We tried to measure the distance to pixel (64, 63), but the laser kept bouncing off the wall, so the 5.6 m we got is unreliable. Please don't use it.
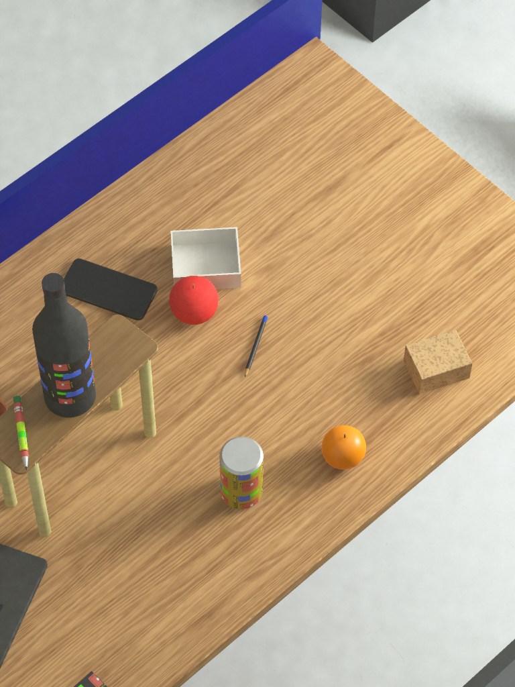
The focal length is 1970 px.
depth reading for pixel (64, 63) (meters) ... 4.53
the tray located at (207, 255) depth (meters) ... 3.29
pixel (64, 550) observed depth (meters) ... 3.01
